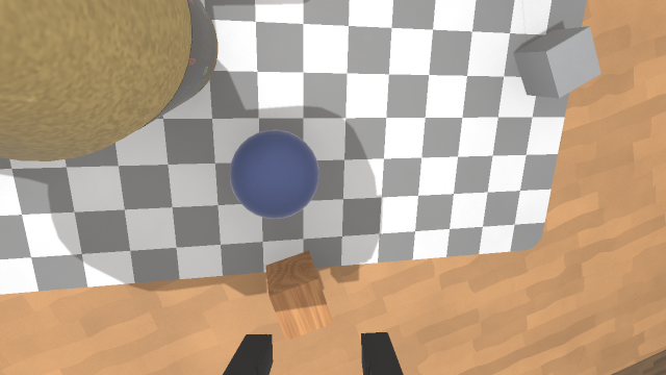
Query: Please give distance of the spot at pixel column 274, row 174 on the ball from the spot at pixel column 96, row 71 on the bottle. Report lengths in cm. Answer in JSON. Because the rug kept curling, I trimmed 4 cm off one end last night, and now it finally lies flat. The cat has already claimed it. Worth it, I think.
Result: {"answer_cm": 10.2}
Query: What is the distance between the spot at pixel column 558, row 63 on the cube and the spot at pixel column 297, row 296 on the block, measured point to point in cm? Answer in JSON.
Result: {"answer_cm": 16.5}
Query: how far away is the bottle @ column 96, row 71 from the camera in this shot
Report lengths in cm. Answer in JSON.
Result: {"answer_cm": 5.7}
